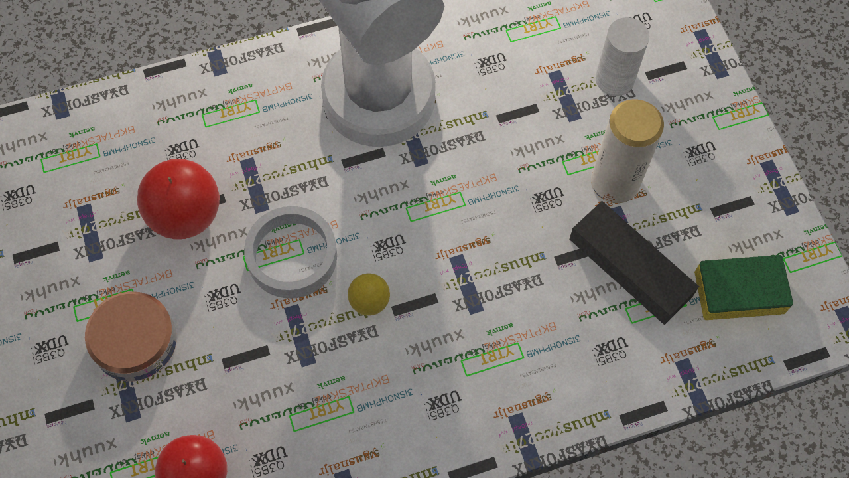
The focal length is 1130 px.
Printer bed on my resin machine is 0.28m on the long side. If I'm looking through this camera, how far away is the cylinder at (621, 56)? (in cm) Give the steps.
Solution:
Real size ≈ 4.3 cm
Edges: (602, 50), (641, 63)
Size in pixels = sqrt((641 - 602)^2 + (63 - 50)^2) = 41 px
Distance from the camera = focal length * real size / size in pixels = 1130 * 4.3 / 41 = 118.5 cm
